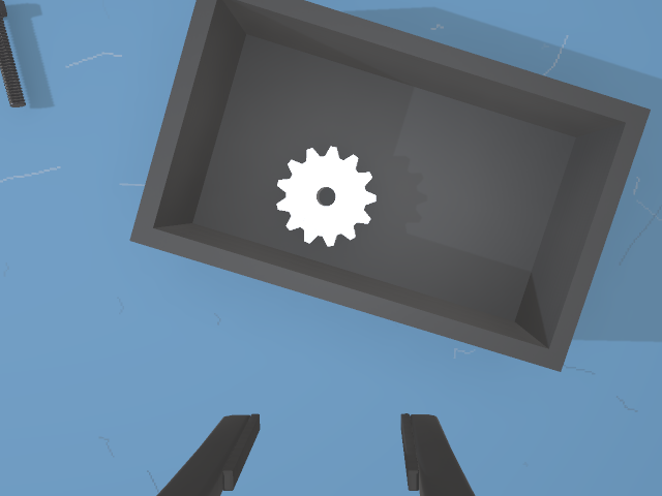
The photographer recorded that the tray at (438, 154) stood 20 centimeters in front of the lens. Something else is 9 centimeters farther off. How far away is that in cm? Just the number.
29
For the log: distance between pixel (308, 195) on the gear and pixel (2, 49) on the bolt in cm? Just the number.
11.4
